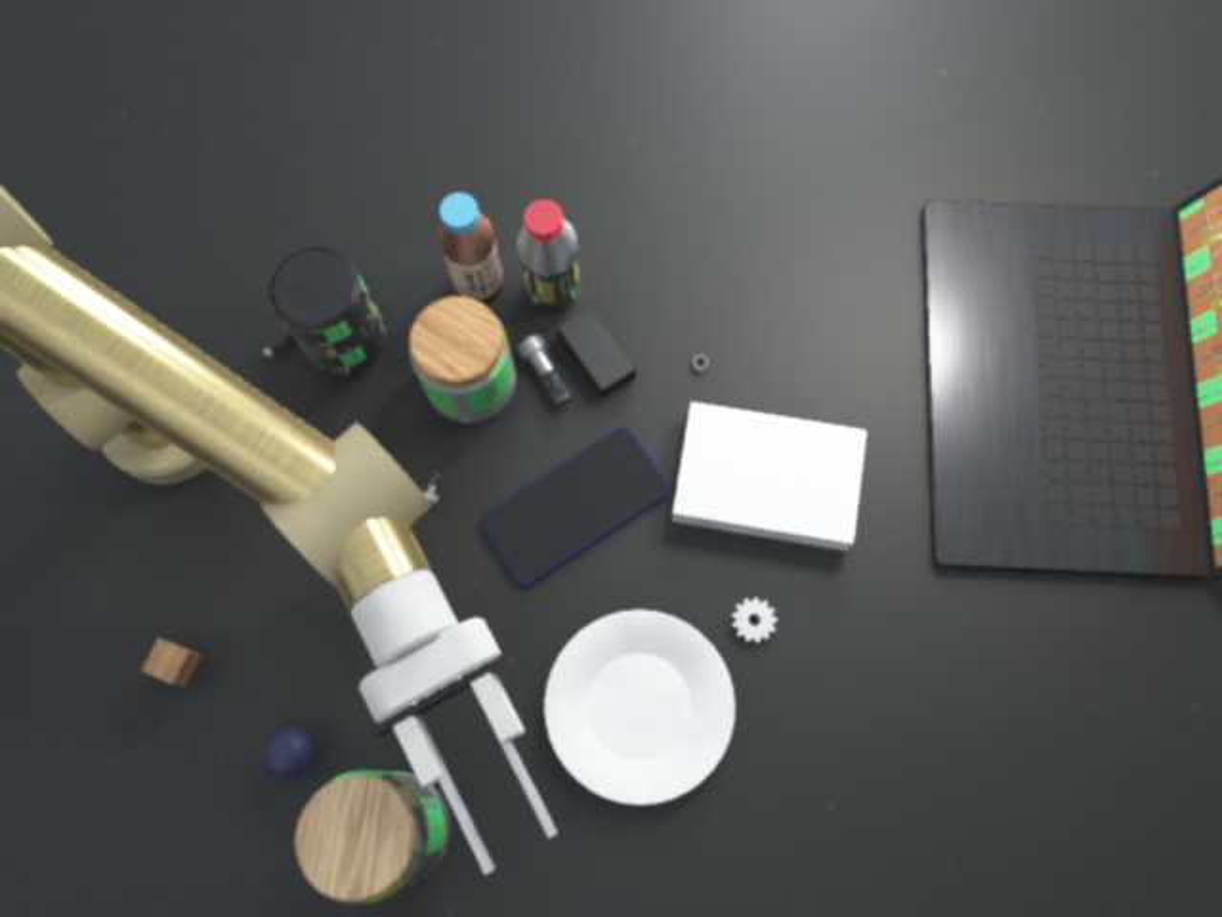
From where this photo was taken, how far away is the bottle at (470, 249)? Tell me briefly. Depth: 923 mm.
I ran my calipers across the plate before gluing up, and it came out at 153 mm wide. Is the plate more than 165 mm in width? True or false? false
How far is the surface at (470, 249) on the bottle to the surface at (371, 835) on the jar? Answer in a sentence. I get 464 mm.
